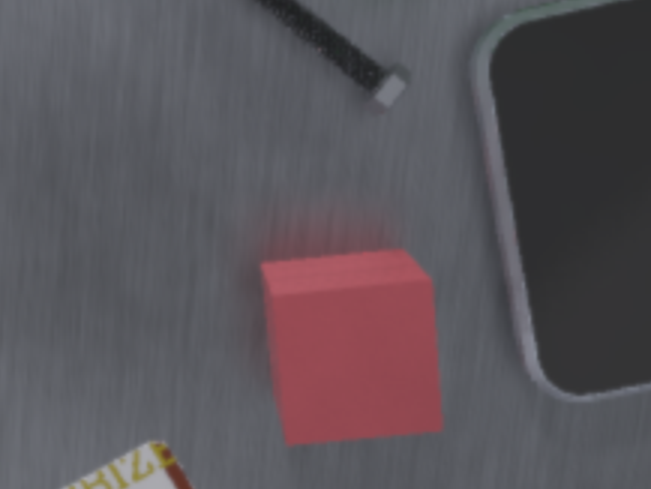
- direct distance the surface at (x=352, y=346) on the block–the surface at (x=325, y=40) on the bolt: 58 millimeters
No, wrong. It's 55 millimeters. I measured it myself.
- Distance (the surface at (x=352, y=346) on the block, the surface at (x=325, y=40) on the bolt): 55 millimeters
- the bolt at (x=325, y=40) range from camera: 216 millimeters
